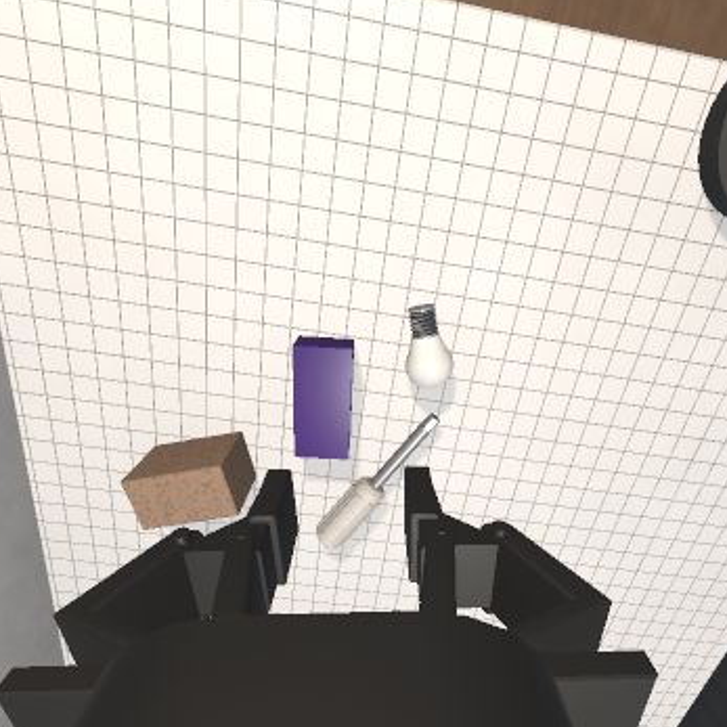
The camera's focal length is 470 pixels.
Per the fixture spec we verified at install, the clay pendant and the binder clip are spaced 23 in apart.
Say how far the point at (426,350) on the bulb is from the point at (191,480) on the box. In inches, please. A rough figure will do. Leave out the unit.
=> 6
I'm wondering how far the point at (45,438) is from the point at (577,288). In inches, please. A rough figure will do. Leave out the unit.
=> 14
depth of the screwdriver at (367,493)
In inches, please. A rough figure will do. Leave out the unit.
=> 12
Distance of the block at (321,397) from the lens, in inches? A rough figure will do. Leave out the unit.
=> 11
